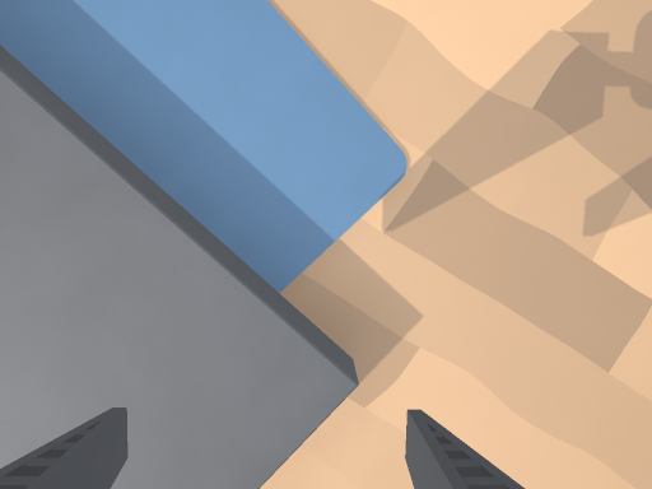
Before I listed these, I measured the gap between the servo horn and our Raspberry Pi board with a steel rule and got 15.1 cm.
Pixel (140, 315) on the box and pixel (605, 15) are 23.6 cm apart.
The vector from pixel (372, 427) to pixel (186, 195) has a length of 13.9 cm.
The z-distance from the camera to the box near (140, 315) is 19.6 cm.
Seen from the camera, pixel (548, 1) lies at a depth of 21.9 cm.
